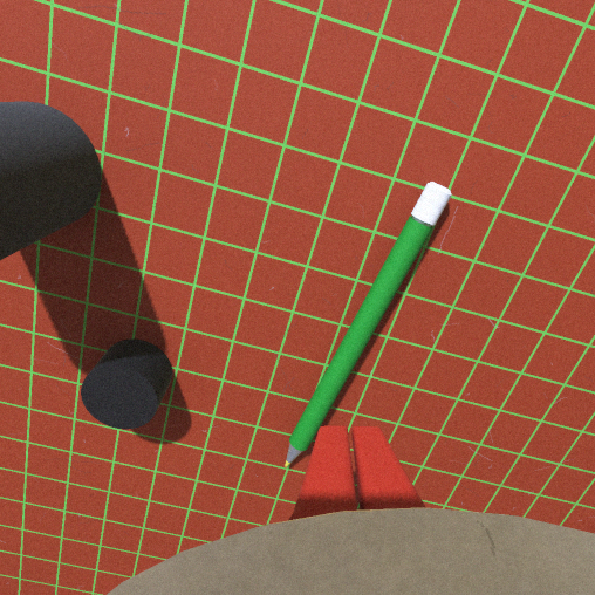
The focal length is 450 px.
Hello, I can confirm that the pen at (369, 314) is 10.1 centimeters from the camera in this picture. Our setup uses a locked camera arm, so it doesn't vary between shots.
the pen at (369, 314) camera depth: 10.1 centimeters
